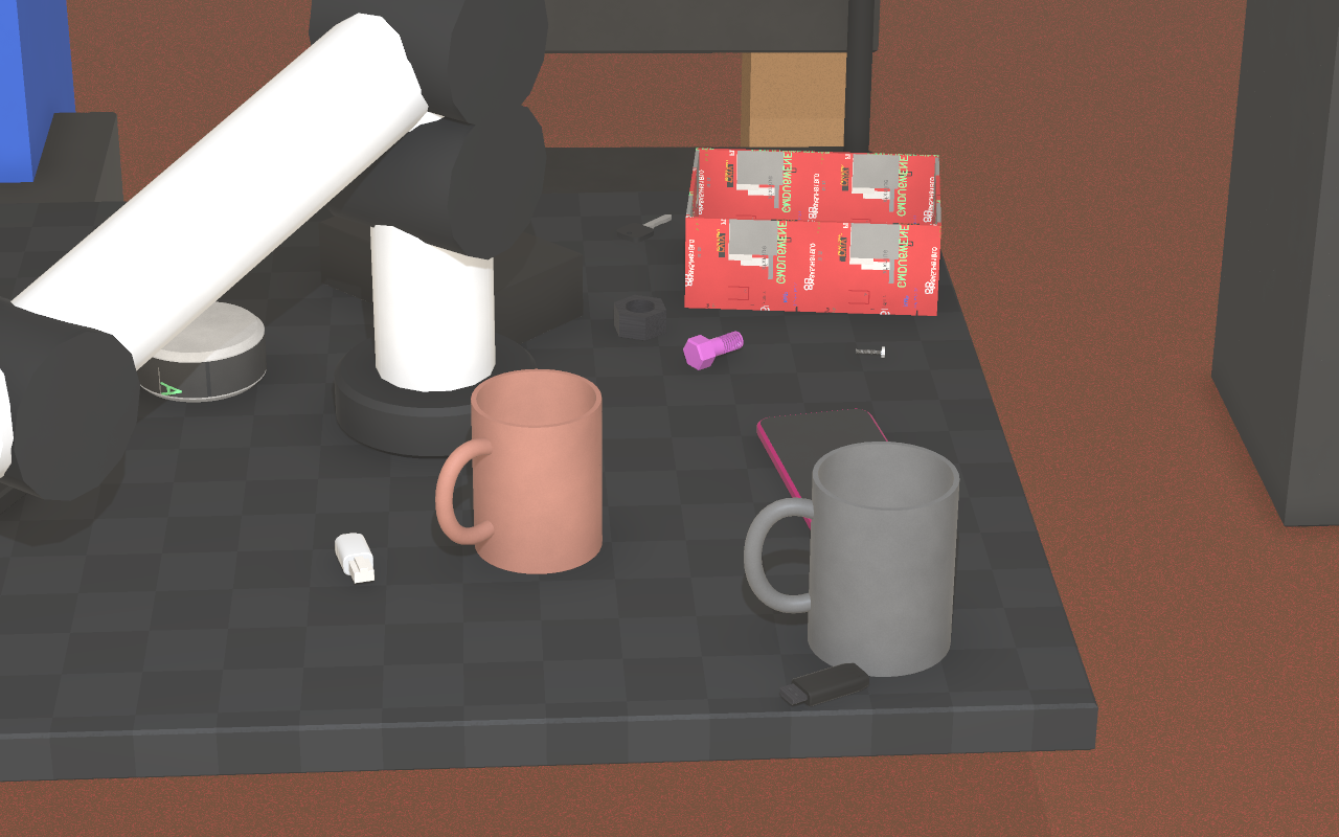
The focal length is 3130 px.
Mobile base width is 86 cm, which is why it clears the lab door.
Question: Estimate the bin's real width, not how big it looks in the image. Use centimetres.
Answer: 17 centimeters

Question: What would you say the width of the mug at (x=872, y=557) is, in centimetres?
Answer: 11 centimeters

